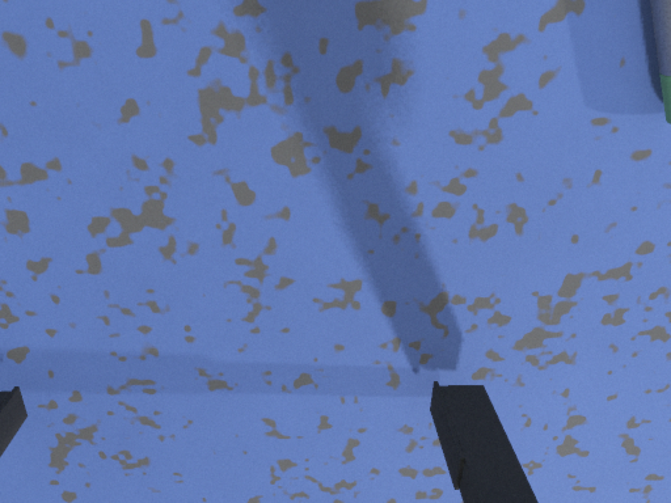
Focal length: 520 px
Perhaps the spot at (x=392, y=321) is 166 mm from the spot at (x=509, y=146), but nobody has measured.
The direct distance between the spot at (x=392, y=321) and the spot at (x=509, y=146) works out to 49 mm.
